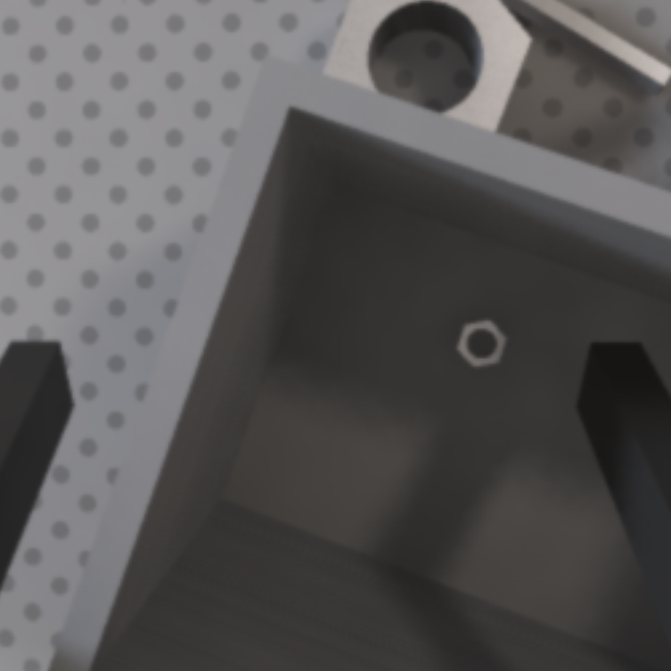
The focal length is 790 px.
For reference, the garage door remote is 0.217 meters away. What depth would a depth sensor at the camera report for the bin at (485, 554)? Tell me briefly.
0.189 meters or so.
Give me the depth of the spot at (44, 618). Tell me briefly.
About 0.2 meters.
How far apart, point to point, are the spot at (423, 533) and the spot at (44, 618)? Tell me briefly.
Looks like 0.097 meters.
